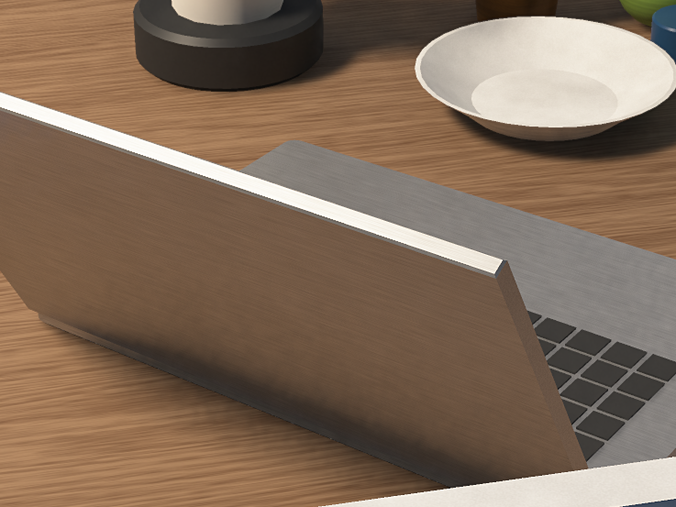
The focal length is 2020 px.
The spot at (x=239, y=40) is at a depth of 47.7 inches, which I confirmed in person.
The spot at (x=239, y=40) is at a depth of 47.7 inches.
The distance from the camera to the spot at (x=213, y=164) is 29.5 inches.
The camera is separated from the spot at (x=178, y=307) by 34.6 inches.
